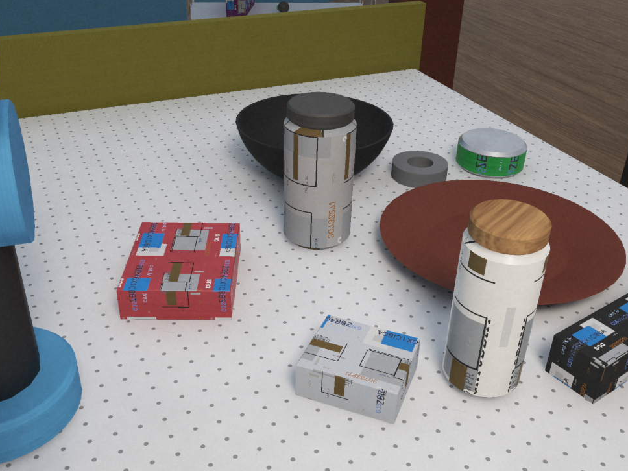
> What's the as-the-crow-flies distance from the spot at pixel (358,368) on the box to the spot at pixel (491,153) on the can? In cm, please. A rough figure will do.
43
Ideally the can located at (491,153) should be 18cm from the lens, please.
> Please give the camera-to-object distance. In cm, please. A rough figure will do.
86
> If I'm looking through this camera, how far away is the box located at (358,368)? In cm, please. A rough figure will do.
52
